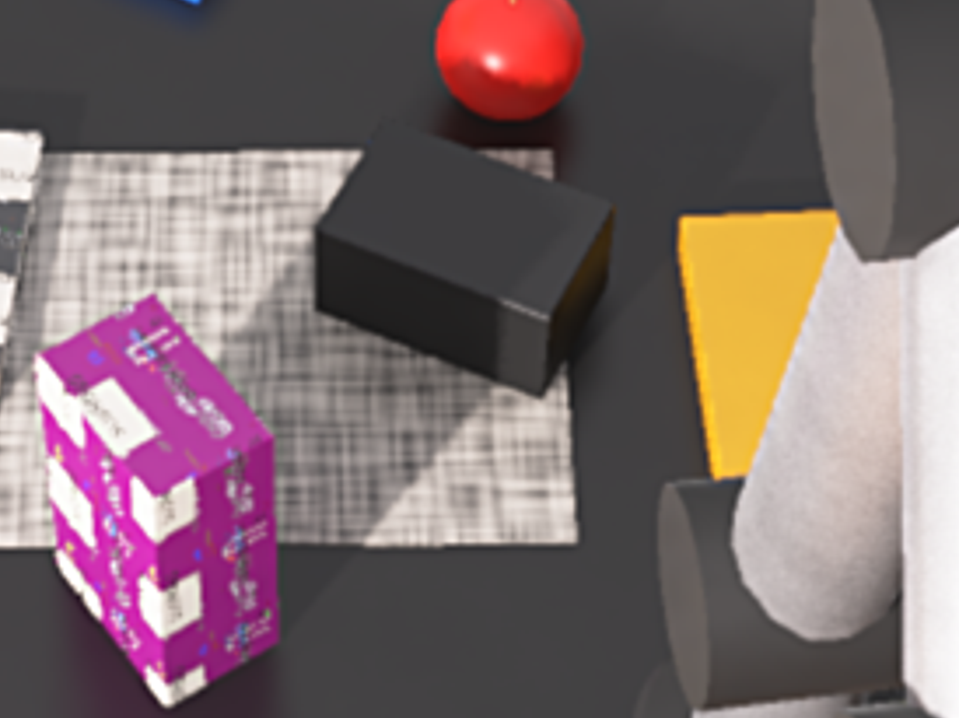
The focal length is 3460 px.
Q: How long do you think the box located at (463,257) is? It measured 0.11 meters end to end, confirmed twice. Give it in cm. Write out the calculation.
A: Real size = 11.0 cm (from the question)
There's nothing to calculate: the length is 11.0 cm.
